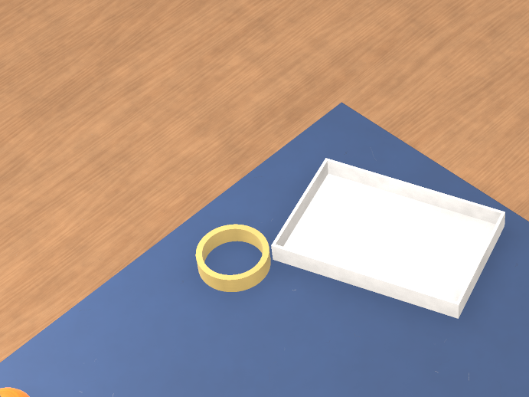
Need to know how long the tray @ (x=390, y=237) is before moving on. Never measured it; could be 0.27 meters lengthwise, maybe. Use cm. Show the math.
Depth ≈ 191.9 cm
Opposite edges: (296, 206), (484, 266)
Span in the image = √((484 - 296)² + (266 - 206)²) = 197 px
Focal length ≈ 1510 px
True span = depth × span in the image / focal length = 191.9 × 197 / 1510 = 25.0 cm
